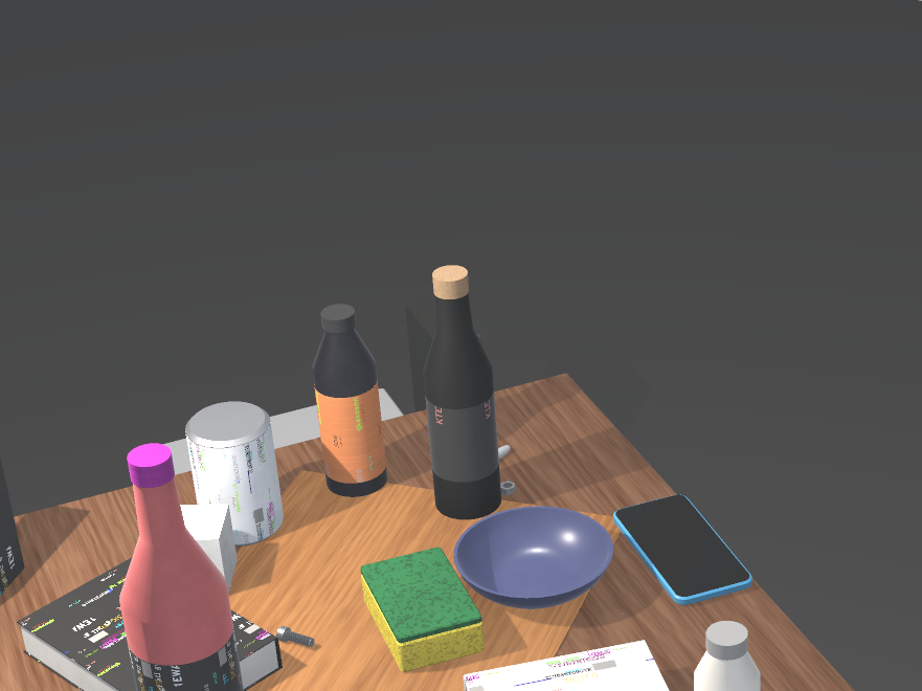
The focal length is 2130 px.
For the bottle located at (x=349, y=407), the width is 0.05 m.
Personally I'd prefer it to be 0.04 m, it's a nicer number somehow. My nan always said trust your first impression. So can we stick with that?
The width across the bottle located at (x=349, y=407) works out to 0.05 m.
